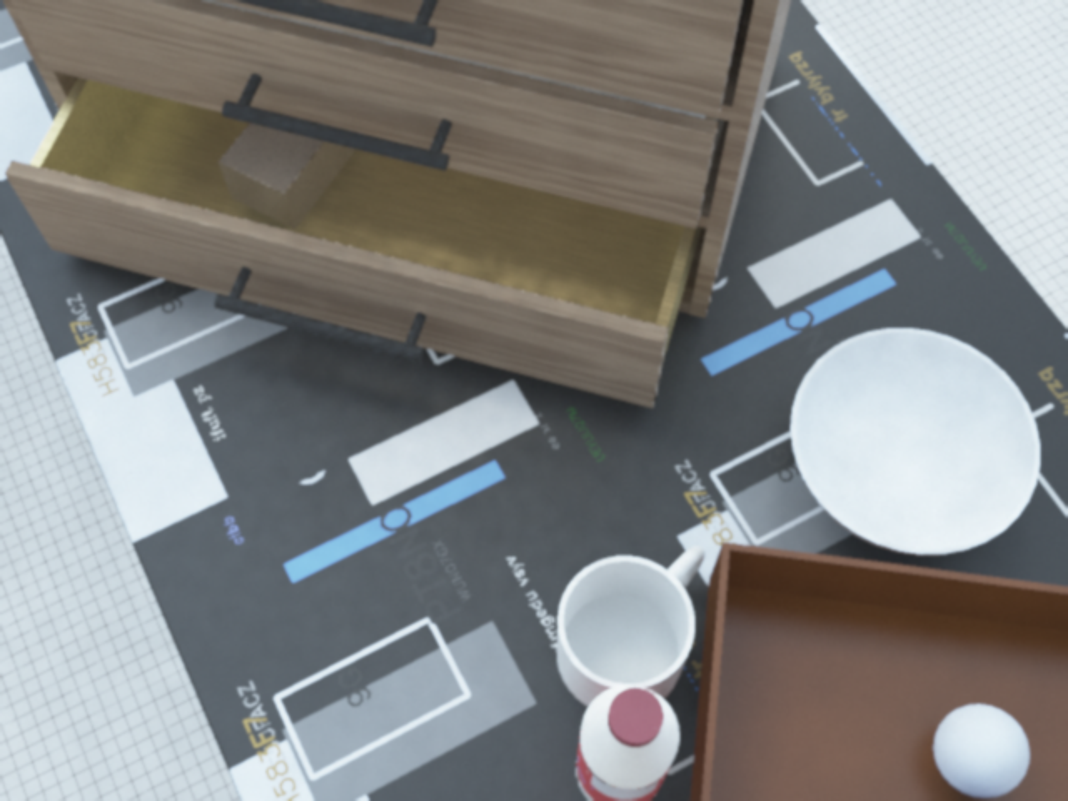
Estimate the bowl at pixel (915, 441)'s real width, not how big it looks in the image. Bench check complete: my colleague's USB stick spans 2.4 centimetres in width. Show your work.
Distance from the camera ≈ 91.3 cm
Opposite edges: (793, 441), (1038, 441)
Size in the image = 1038 − 793 = 245 px
Focal length ≈ 1310 px
Physical size = distance from the camera × size in the image ÷ focal length = 91.3 × 245 ÷ 1310 = 17.1 cm
